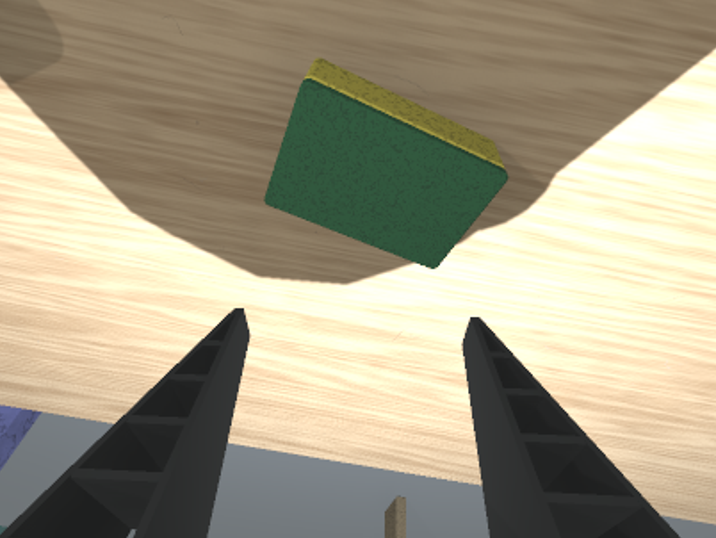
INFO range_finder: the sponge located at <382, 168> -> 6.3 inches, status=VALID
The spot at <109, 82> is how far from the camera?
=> roughly 7 inches
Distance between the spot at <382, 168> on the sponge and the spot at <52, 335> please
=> roughly 12.6 inches
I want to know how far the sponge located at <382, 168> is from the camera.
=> 6.3 inches
